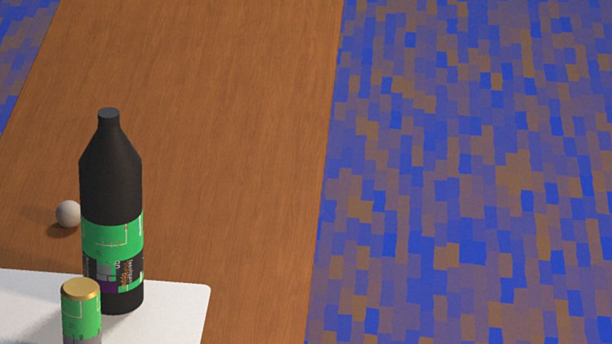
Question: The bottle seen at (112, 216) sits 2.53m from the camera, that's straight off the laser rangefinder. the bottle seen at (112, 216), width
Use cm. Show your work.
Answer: Distance ≈ 253.0 cm, as given
Endpoints: (80, 211), (142, 210)
Size in the image = √((142 − 80)² + (211 − 210)²) = 62 px
Focal length ≈ 1620 px
Physical size = distance × size in the image ÷ focal length = 253.0 × 62 ÷ 1620 = 9.7 cm
